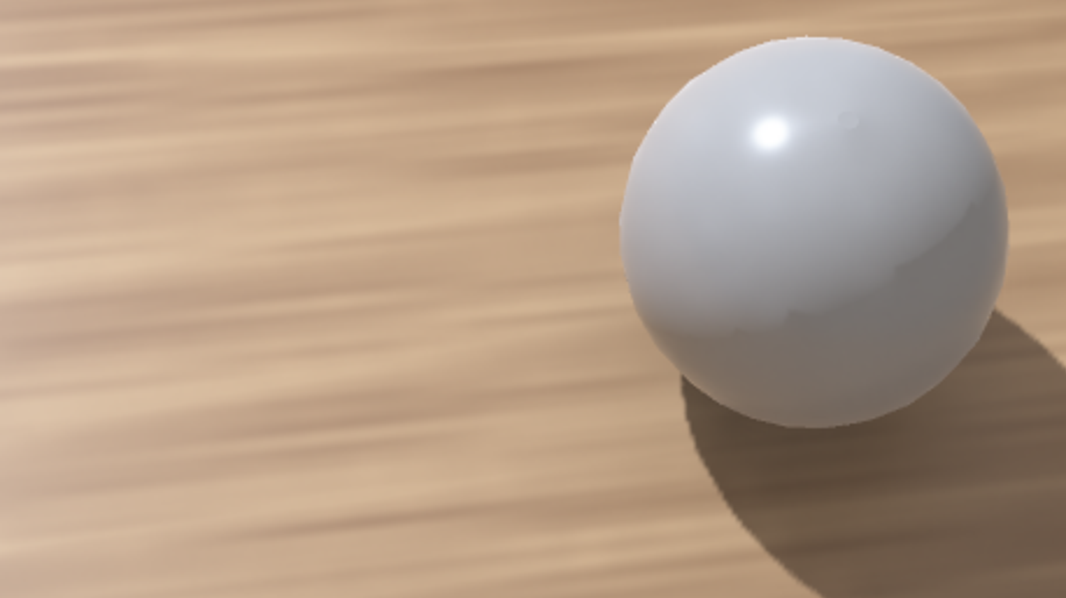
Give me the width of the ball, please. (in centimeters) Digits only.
4.1

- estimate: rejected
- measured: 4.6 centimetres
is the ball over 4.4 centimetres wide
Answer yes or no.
yes

